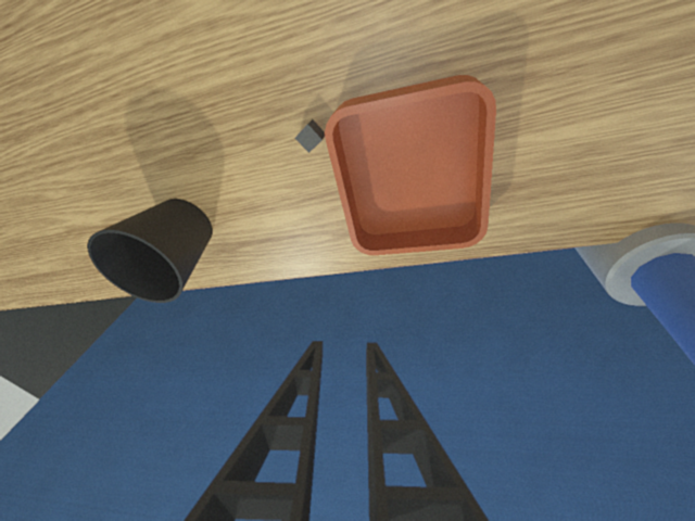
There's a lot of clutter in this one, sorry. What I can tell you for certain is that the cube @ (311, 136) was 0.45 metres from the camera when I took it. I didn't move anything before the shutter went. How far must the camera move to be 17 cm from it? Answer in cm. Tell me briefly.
That would be 28 cm.
